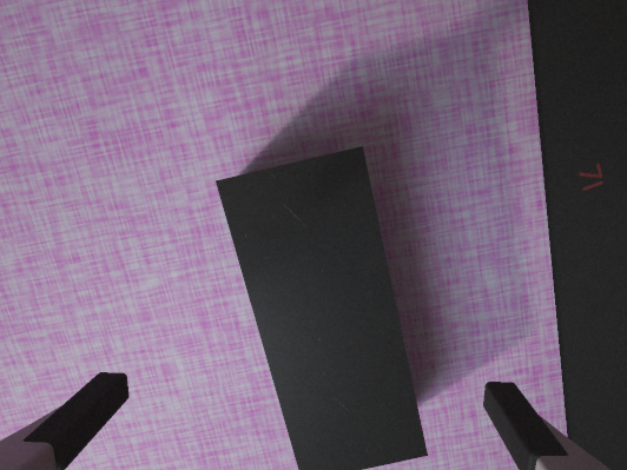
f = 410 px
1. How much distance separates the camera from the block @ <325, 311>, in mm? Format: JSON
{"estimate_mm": 156}
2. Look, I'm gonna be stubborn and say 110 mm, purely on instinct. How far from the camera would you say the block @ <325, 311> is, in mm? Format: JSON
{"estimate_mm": 156}
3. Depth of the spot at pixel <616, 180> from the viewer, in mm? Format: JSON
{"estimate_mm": 176}
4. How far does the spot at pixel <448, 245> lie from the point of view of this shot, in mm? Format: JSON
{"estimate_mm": 182}
